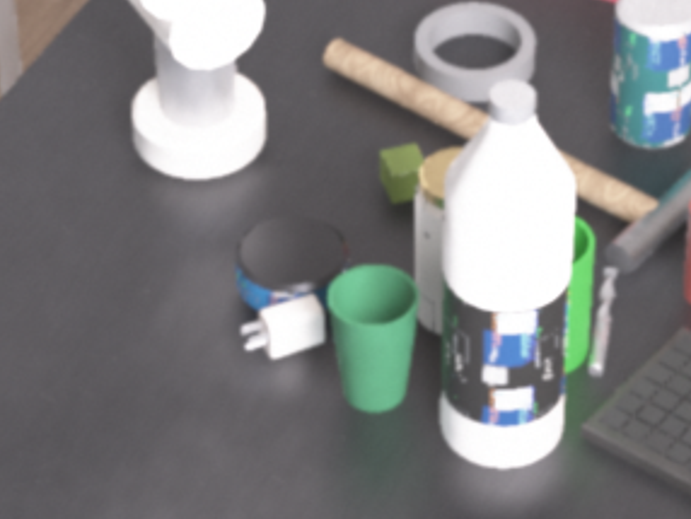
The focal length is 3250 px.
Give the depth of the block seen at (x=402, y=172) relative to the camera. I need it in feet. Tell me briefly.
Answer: 8.2 ft from the camera.
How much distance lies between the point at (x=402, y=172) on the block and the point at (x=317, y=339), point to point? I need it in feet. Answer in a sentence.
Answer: The distance is about 0.6 ft.
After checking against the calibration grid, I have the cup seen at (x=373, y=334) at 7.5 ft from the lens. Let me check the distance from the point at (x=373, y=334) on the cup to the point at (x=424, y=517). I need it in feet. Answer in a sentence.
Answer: It comes to 0.4 ft.
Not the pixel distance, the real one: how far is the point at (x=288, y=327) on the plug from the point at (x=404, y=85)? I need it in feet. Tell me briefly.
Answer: 1 ft
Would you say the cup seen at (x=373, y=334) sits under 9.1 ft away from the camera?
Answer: yes
